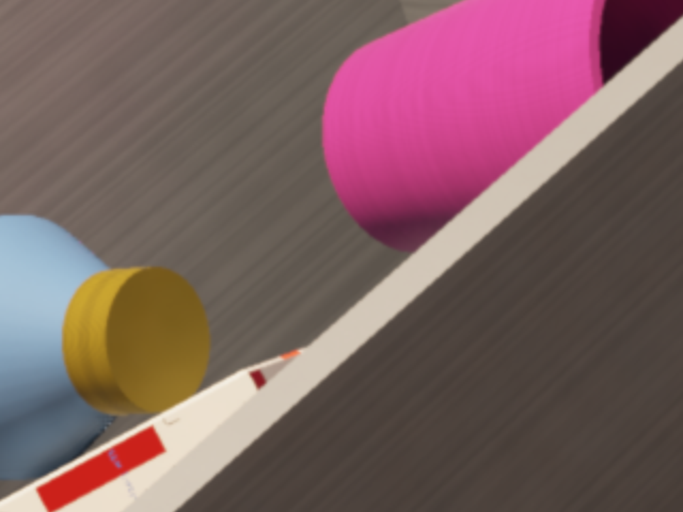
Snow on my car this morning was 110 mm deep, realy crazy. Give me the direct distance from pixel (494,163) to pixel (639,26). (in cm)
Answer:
6.2
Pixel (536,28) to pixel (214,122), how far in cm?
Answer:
12.8
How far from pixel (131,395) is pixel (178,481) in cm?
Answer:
19.5
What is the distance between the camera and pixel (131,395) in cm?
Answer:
109.6
